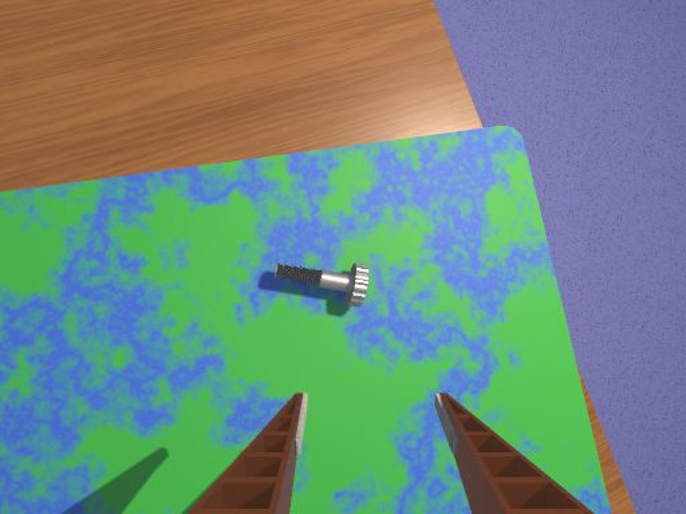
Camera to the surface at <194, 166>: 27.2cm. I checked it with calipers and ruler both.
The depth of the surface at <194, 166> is 27.2cm.
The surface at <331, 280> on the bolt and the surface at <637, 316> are 153.1cm apart.
